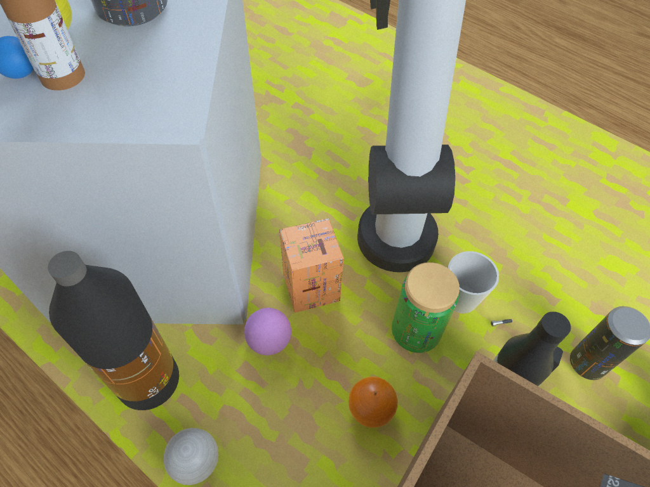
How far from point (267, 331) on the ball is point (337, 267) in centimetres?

12.9

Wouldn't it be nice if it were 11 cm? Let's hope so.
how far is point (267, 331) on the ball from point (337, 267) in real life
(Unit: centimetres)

12.9

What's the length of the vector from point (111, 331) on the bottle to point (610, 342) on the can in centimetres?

59.6

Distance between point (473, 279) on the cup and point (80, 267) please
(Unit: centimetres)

56.3

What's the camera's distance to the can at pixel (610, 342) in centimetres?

70

